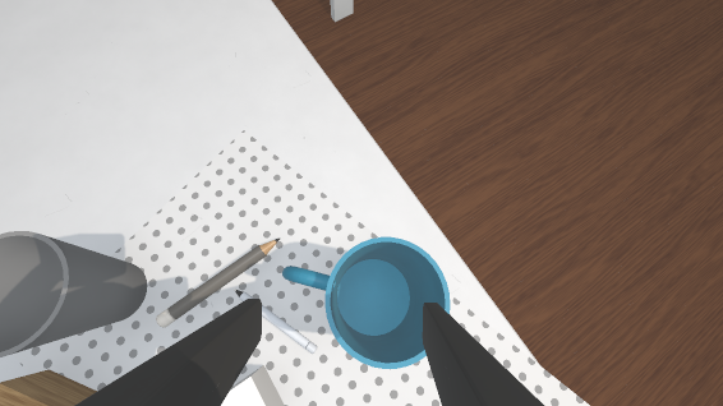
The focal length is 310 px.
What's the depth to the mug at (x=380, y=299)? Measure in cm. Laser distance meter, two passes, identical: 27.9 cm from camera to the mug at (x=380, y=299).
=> 27.9 cm
